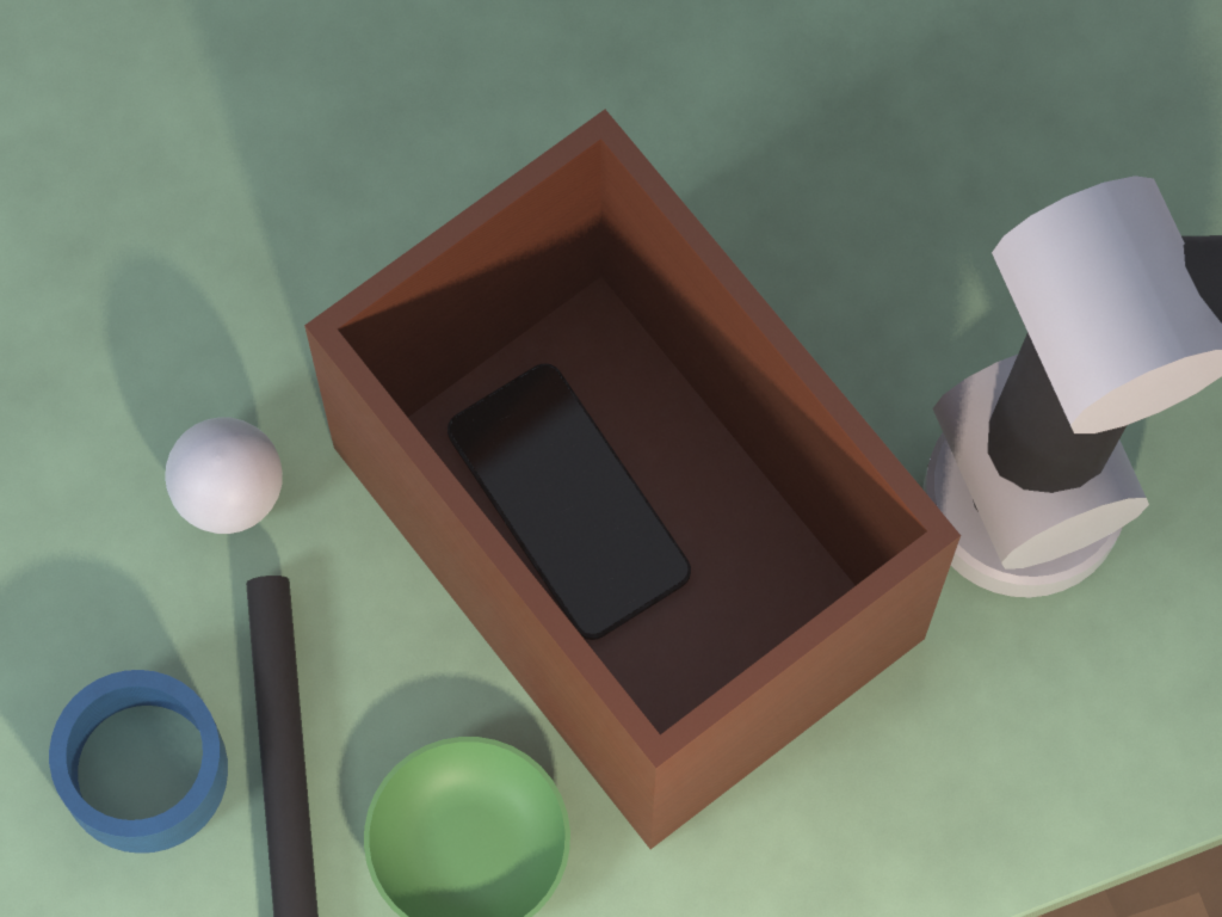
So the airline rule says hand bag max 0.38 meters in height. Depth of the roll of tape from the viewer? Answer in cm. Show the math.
True span ≈ 9.4 cm
Opposite edges: (68, 808), (210, 713)
Span in the image = √((210 - 68)² + (808 - 713)²) = 171 px
Focal length ≈ 3630 px
Distance = focal length · true span / span in the image = 3630 · 9.4 / 171 = 199.5 cm
